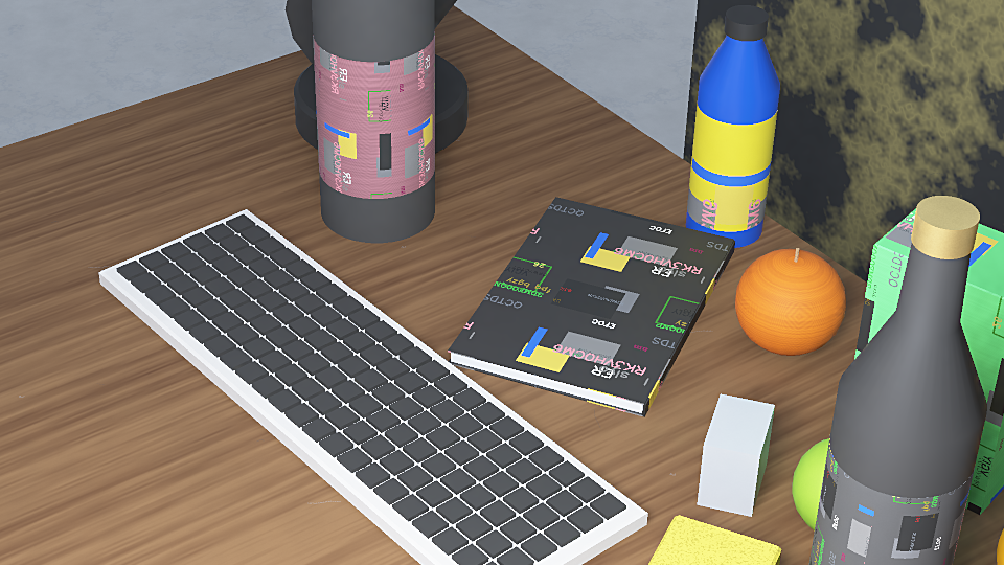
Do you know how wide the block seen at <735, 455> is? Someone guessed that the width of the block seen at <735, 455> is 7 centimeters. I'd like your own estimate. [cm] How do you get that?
Depth ≈ 114.1 cm
Edges: (703, 448), (765, 461)
Apparent size = √((765 − 703)² + (461 − 448)²) = 63 px
Focal length ≈ 1870 px
Actual size = depth × apparent size / focal length = 114.1 × 63 / 1870 = 3.8 cm
